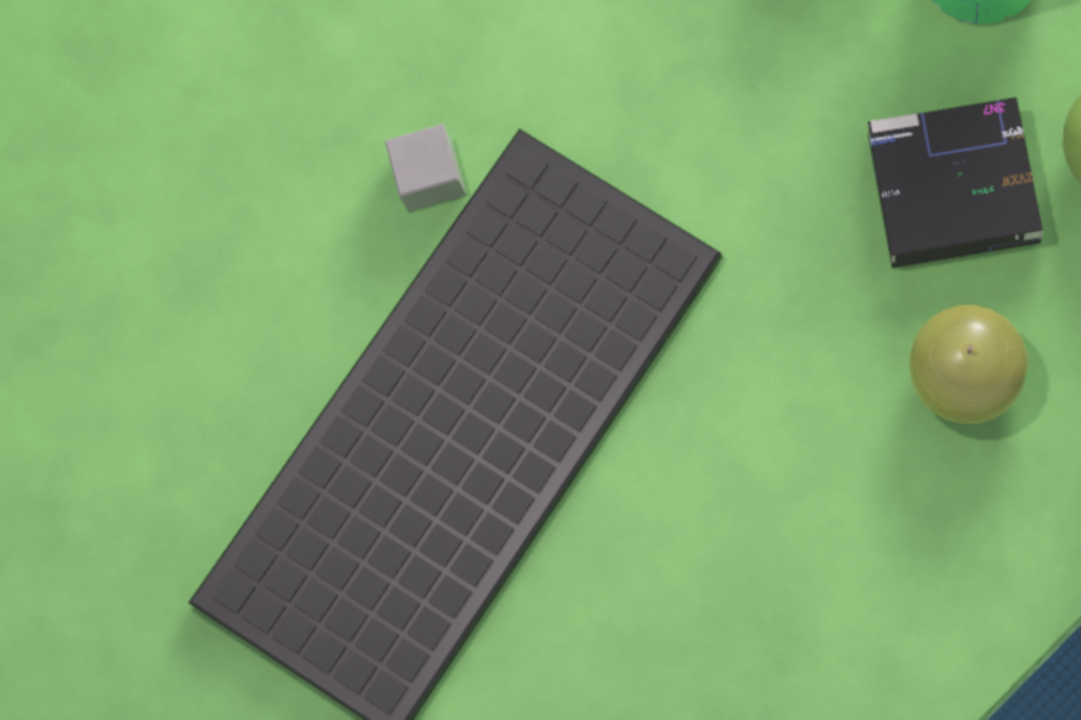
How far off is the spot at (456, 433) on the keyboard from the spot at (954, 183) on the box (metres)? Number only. 0.29
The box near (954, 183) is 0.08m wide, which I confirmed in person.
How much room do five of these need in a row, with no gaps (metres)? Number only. 0.4
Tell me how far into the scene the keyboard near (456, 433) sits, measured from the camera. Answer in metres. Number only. 1.49
